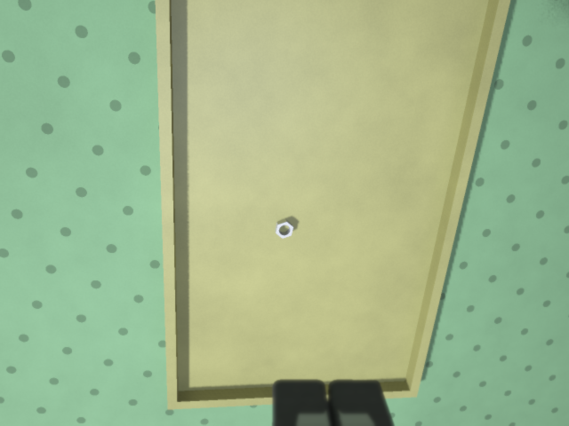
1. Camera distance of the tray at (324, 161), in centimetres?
26.5 cm
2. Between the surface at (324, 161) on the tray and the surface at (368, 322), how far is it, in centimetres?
12.3 cm
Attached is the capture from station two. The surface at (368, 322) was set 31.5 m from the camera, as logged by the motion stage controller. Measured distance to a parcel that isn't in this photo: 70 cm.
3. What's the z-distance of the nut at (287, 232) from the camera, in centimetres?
27.7 cm
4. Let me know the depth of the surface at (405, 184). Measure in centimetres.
27.8 cm
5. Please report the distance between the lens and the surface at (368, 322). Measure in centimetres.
It looks closer to 31.5 cm, so I'd double-check that 31.5 m.
